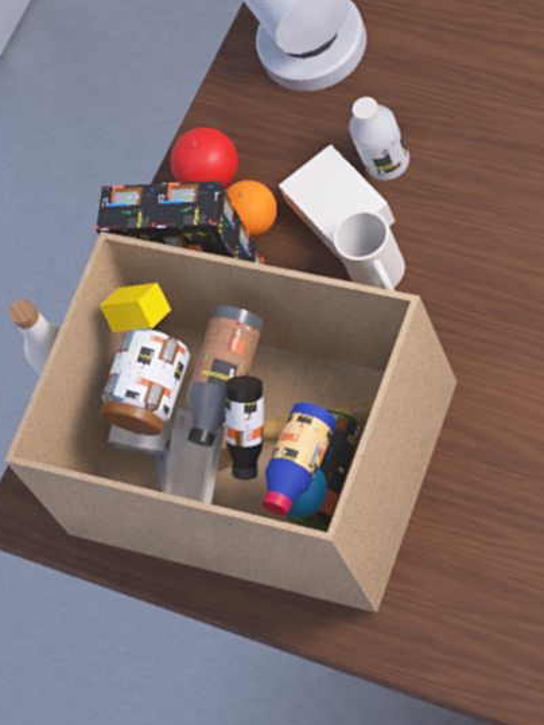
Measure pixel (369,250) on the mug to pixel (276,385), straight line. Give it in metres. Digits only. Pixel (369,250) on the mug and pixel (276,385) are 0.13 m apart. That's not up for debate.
0.13
